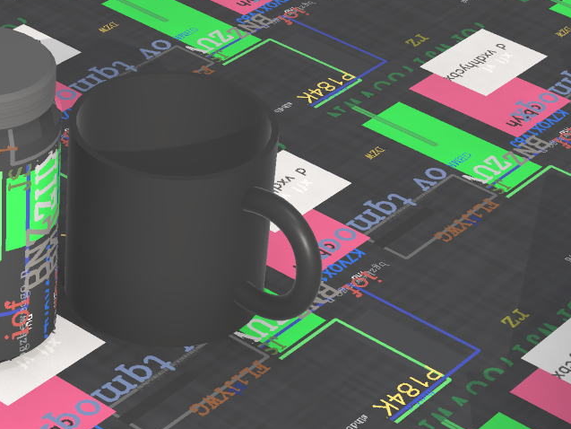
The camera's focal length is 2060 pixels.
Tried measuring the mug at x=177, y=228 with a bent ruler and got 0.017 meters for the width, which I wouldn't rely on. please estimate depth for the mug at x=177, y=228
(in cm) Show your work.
True span ≈ 9.3 cm
Edges: (66, 208), (295, 208)
Span in the image = 295 - 66 = 229 px
Distance from the camera = focal length × true span / span in the image = 2060 × 9.3 / 229 = 83.7 cm
